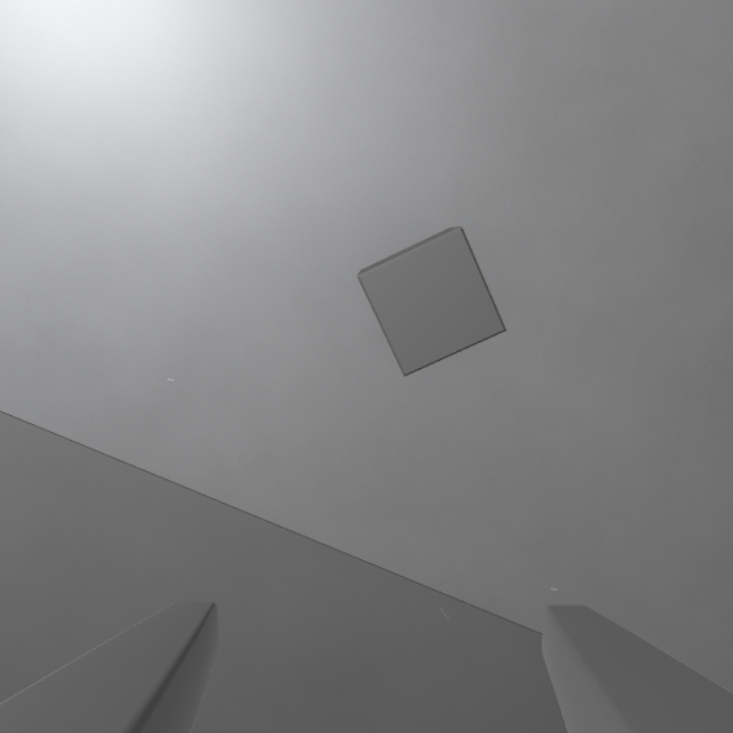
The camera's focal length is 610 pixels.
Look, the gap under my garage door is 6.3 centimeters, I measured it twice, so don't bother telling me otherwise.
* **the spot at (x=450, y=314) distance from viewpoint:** 17.6 centimeters
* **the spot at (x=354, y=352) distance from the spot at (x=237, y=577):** 9.8 centimeters
